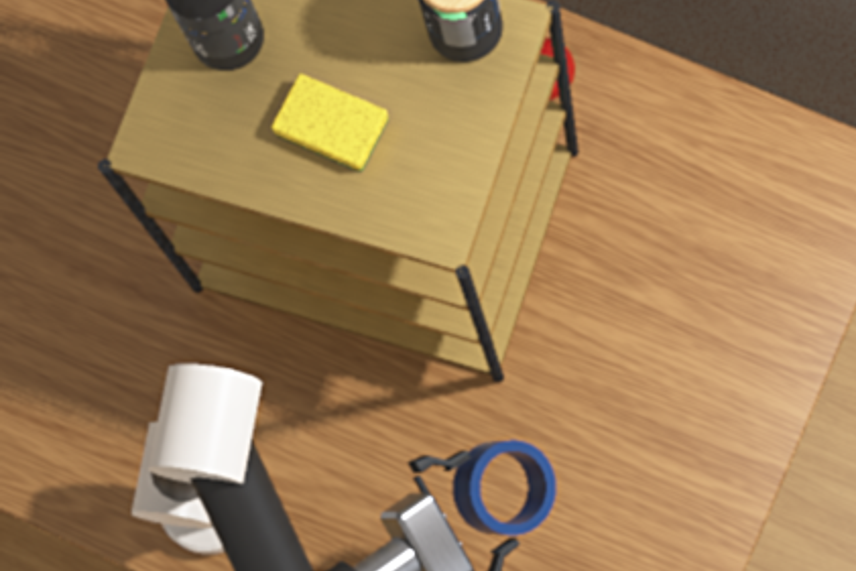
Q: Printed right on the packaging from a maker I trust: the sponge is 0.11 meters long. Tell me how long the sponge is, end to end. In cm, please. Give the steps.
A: Actual size ≈ 11.0 cm, as given
So the length is 11.0 cm.
